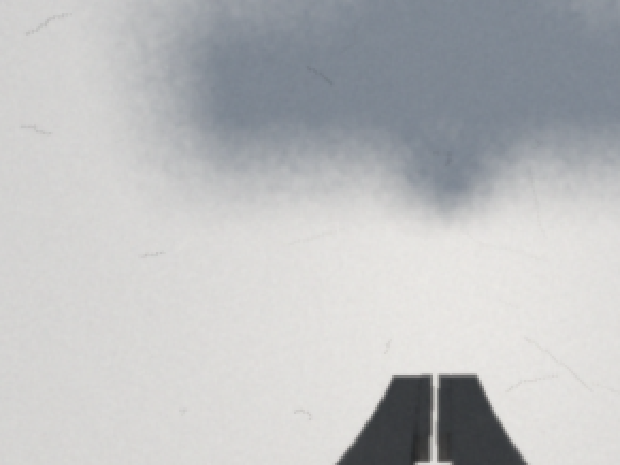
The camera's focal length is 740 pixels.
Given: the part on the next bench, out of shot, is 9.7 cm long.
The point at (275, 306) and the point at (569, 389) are 7.9 cm apart.
